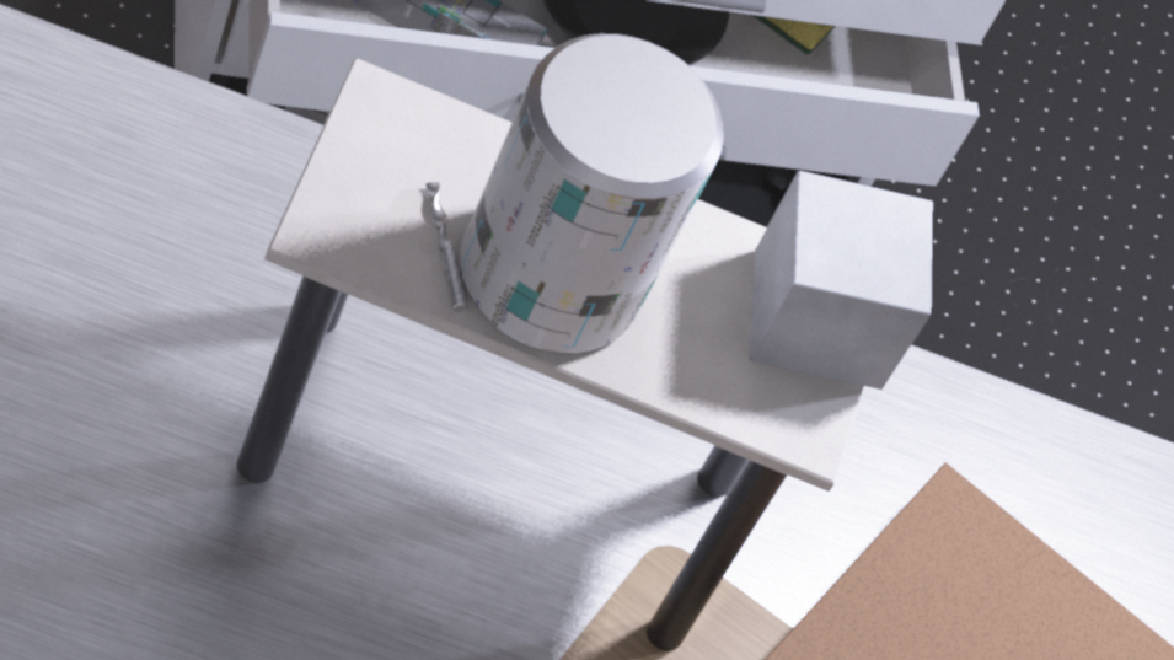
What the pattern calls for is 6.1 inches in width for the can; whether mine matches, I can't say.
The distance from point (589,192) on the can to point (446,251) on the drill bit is 4.2 inches.
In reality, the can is 2.8 inches wide.
